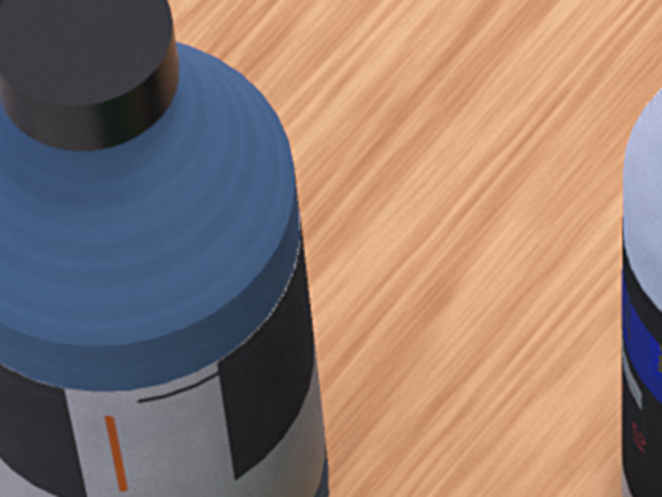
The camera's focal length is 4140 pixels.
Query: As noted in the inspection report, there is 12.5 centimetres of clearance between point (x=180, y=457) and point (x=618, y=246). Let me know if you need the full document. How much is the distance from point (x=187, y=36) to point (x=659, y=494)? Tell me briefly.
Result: 15.2 centimetres
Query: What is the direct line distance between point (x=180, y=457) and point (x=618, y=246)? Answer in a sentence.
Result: It comes to 12.5 centimetres.
